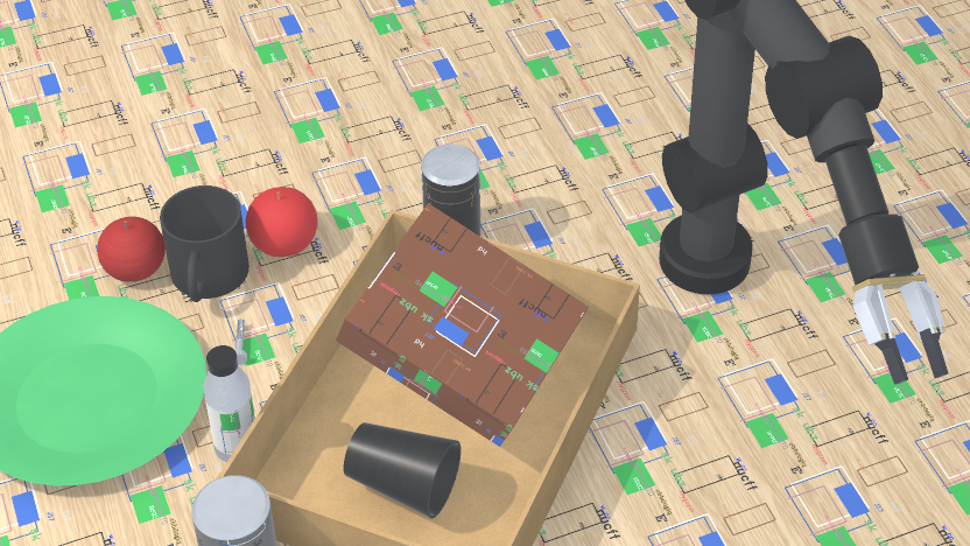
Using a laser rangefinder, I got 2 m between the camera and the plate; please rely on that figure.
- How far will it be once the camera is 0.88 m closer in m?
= 1.12
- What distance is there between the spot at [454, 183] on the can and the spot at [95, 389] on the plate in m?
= 0.45
